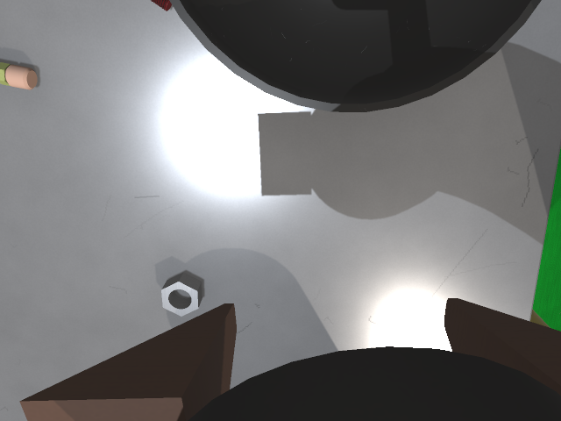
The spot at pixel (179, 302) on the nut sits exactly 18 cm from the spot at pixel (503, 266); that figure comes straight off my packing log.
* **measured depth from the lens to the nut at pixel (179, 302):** 22.1 cm
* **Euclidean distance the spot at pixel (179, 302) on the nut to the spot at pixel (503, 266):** 18 cm
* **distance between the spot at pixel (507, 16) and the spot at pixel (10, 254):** 25.7 cm
